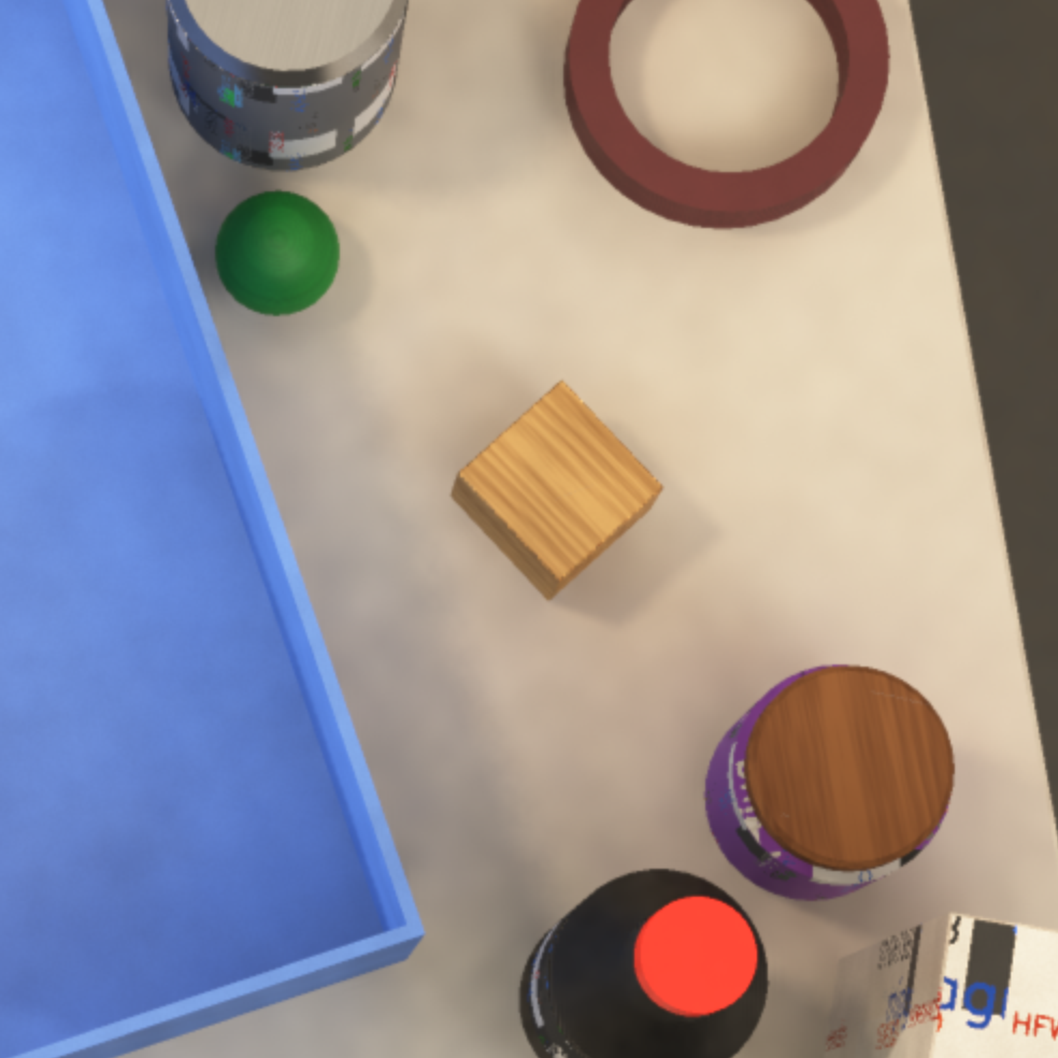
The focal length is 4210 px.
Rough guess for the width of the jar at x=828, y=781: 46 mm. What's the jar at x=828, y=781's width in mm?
roughly 63 mm
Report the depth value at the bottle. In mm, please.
roughly 1101 mm
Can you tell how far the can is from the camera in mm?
roughly 1258 mm
